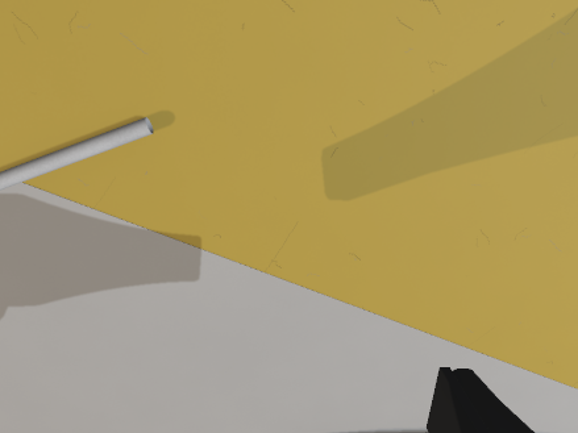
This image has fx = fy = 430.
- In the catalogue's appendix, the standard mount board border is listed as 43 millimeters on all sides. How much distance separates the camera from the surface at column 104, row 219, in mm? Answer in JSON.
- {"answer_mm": 138}
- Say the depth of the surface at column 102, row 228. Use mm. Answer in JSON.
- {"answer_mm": 139}
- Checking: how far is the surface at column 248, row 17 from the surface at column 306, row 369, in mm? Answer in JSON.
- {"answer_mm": 134}
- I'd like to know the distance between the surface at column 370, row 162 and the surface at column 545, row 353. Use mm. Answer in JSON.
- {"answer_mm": 124}
